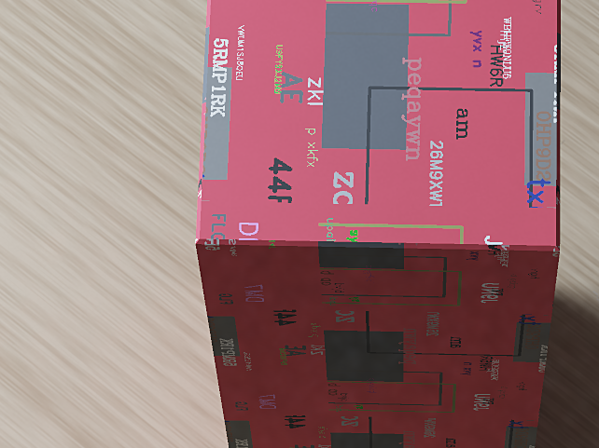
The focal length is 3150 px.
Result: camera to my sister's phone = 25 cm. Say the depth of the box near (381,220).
61 cm
